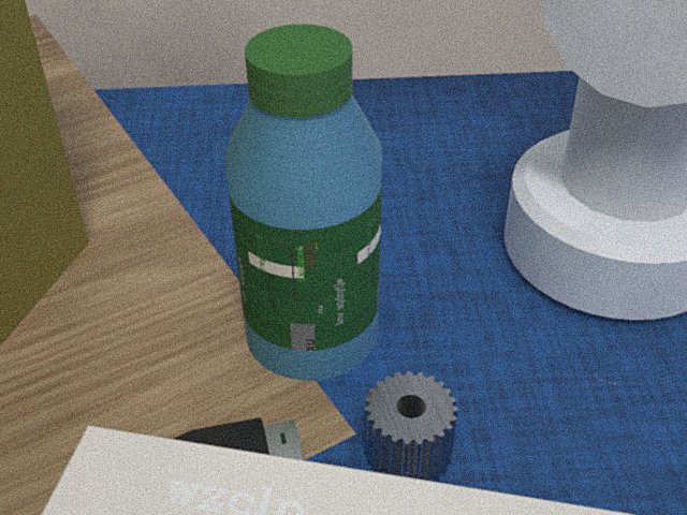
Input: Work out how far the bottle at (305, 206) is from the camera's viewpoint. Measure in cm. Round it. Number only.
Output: 24
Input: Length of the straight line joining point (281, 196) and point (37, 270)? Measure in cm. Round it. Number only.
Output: 12
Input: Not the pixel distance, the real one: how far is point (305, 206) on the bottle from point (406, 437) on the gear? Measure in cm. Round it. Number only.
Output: 7
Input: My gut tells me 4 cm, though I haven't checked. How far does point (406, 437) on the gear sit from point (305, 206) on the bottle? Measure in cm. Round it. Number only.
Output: 7
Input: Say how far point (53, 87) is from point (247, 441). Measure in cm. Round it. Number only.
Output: 26
